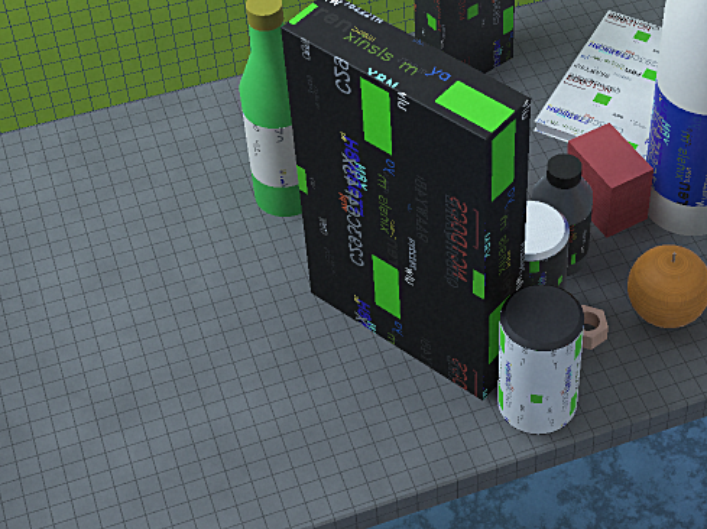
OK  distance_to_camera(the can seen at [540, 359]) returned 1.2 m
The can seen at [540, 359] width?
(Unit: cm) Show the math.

Distance from the camera: about 120.0 cm, as given
Endpoints: (499, 357), (580, 361)
Apparent size = sqrt((580 - 499)^2 + (361 - 357)^2) = 81 px
Focal length: about 1590 px
Actual size = distance from the camera * apparent size / focal length = 120.0 * 81 / 1590 = 6.1 cm
